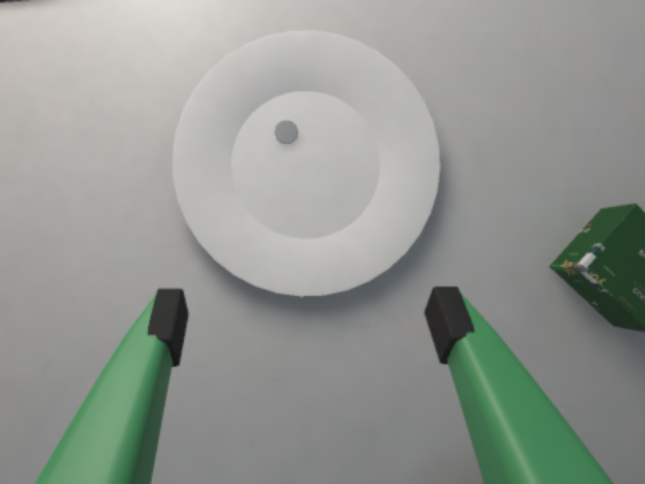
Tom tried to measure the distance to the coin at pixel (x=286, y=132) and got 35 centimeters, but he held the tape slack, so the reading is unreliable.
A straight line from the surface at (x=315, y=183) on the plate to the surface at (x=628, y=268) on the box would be 25 centimeters long.
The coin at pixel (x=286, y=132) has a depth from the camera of 36 centimeters.
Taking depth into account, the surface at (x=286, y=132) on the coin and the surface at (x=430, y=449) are 29 centimeters apart.
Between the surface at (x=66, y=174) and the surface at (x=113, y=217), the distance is 5 centimeters.
